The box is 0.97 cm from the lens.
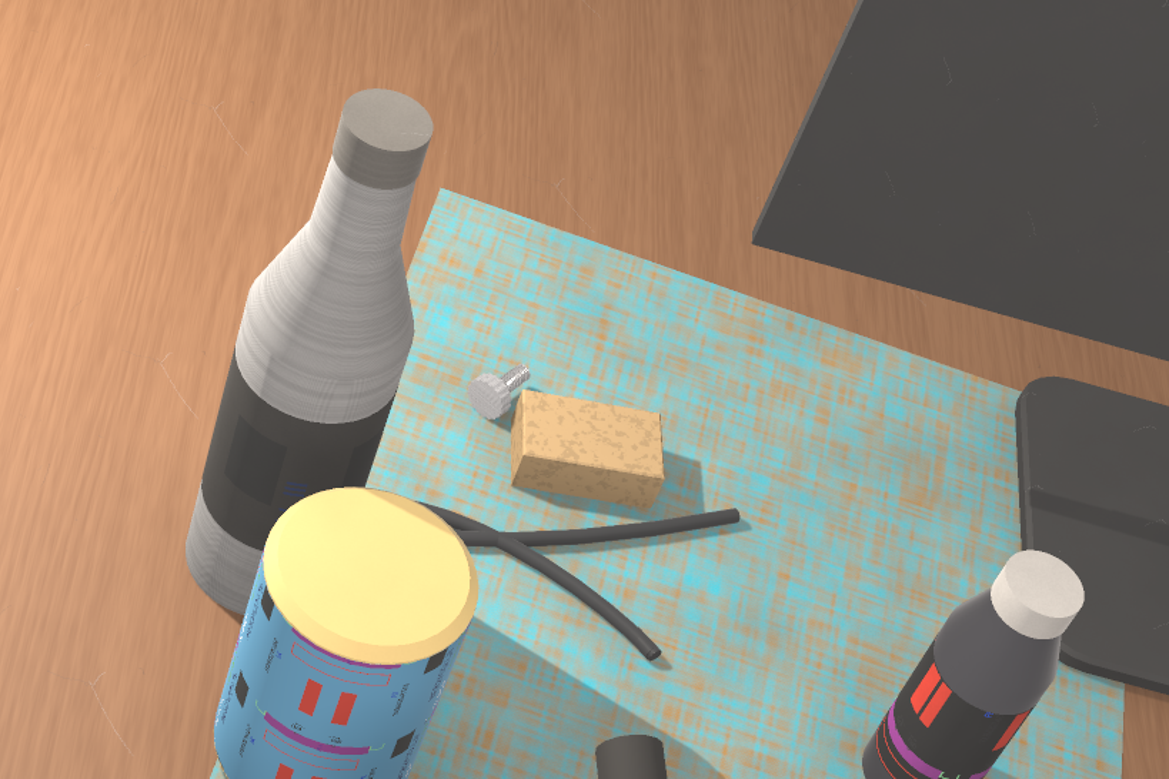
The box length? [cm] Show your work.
0.97 cm can't be right, so I'll go by the picture.
Depth ≈ 97.0 cm
Edge pixels: (511, 436), (663, 461)
Size in pixels = sqrt((663 - 511)^2 + (461 - 436)^2) = 154 px
Focal length ≈ 2330 px
True size = depth * size in pixels / focal length = 97.0 * 154 / 2330 = 6.4 cm
